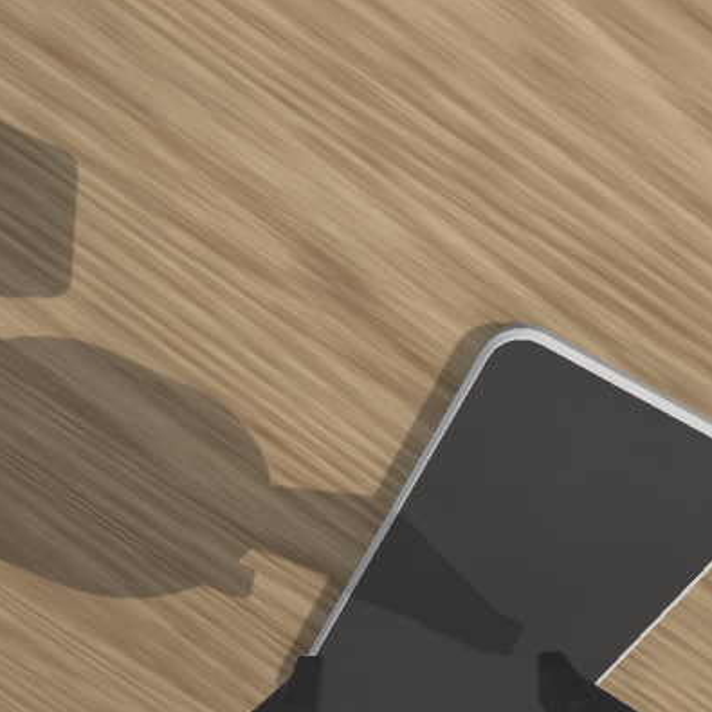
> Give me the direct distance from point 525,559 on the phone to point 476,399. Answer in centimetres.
4.4 cm
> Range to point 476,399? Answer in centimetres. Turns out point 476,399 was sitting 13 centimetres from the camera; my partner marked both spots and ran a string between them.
13 cm
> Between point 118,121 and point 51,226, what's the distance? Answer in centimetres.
3.5 cm
